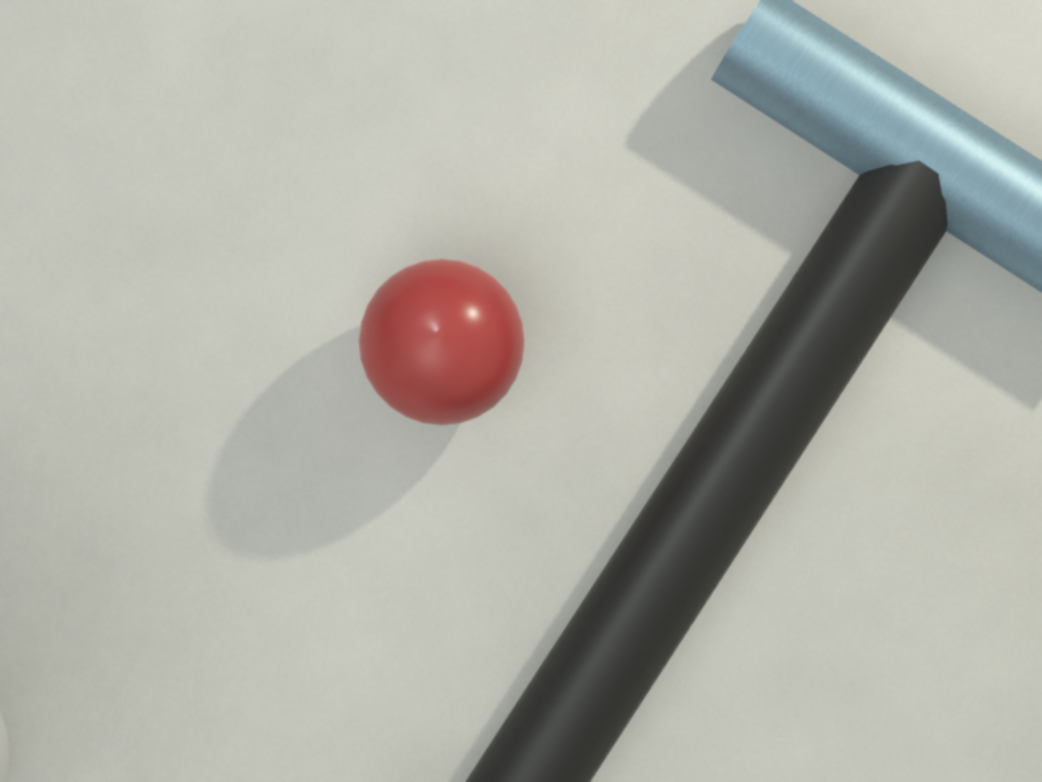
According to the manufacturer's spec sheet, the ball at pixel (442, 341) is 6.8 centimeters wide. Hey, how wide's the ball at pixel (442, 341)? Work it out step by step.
Physical size = 6.8 cm (your figure)
Answer: 6.8 cm
